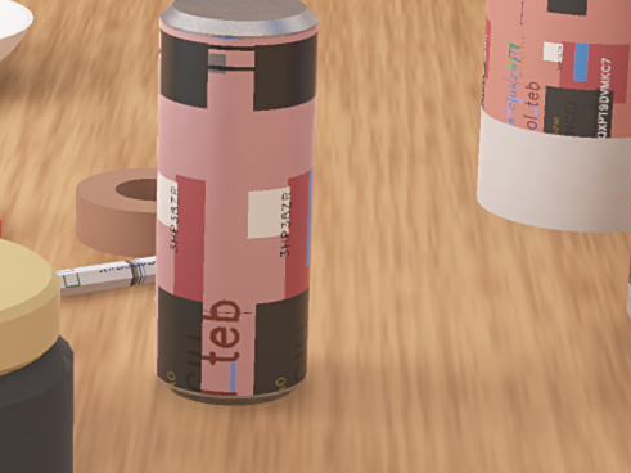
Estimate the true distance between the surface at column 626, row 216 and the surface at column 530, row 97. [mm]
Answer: ~64mm
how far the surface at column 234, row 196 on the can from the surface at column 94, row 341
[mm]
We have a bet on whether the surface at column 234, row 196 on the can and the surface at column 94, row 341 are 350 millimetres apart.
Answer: ~112mm
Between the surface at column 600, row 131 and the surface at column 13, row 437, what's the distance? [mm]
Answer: ~586mm
